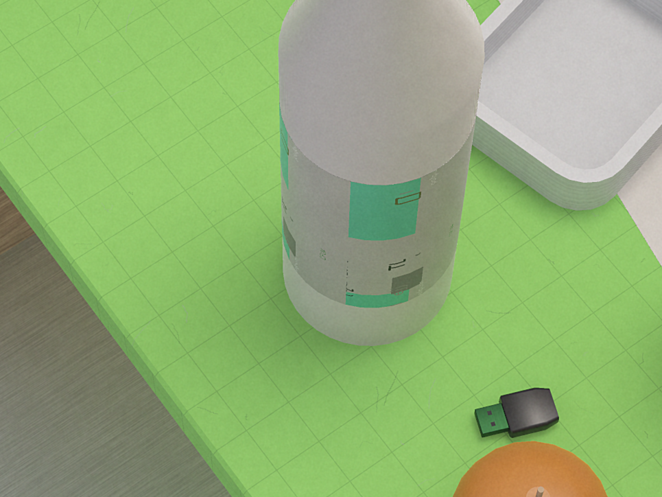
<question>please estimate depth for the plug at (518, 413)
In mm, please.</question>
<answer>886 millimeters.</answer>
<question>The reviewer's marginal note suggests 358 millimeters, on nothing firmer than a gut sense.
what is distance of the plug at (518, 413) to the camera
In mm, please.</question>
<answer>886 millimeters.</answer>
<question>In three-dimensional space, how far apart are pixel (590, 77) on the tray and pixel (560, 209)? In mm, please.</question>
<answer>70 millimeters.</answer>
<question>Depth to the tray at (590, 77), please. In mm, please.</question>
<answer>966 millimeters.</answer>
